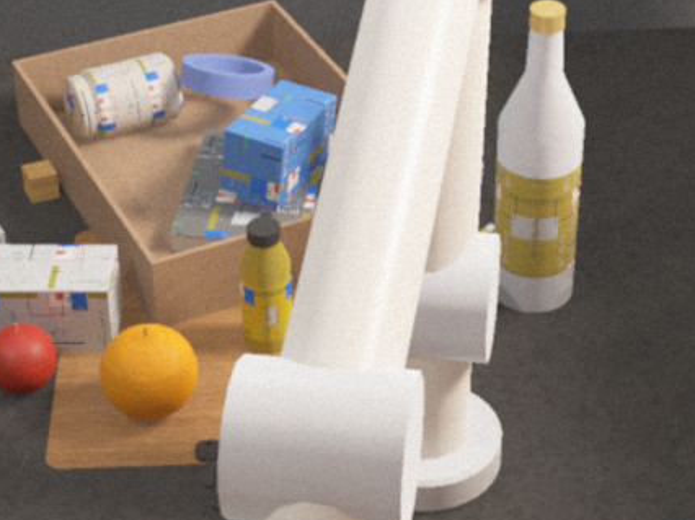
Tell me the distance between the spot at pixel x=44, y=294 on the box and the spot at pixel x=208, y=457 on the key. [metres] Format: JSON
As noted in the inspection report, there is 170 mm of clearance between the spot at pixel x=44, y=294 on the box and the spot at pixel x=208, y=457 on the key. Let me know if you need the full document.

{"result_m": 0.17}

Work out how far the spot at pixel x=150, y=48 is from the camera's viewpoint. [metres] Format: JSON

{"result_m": 1.63}

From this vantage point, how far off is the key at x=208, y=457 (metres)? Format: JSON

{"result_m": 1.28}

